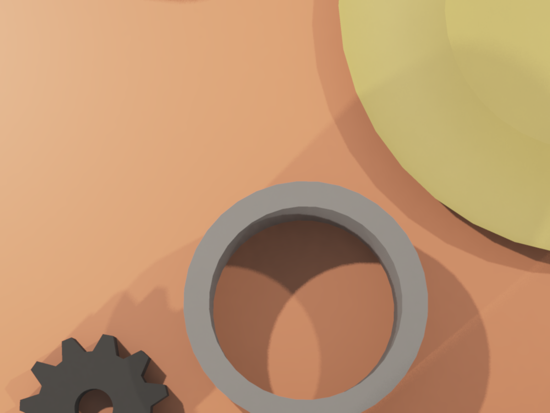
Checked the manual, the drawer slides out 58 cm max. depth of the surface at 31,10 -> approximately 74.7 cm
